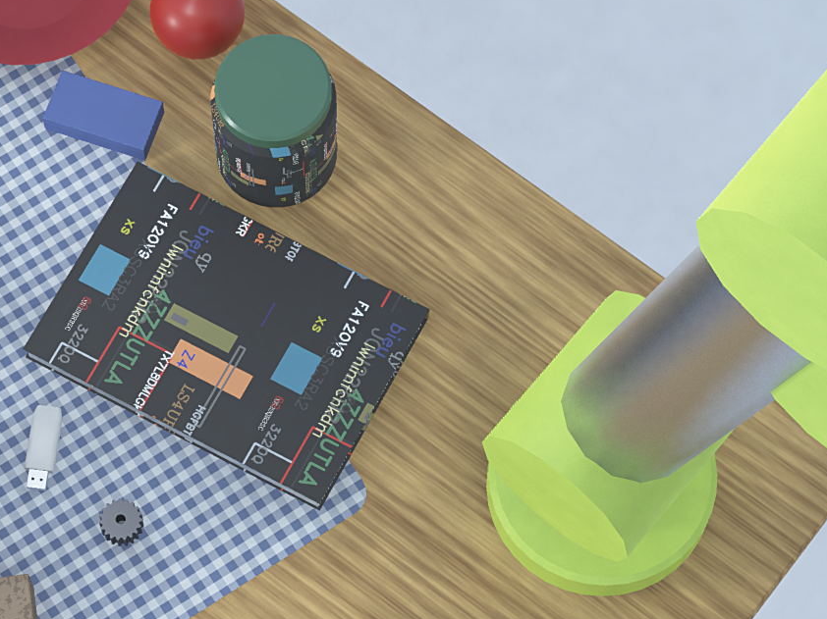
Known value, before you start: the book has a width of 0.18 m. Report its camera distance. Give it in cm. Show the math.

Physical size ~ 18.0 cm, as given
Endpoints: (172, 434), (278, 232)
Apparent size = sqrt((278 - 172)**2 + (434 - 232)**2) = 228 px
Focal length ~ 2960 px
Distance = focal length * physical size / apparent size = 2960 * 18.0 / 228 = 233.7 cm
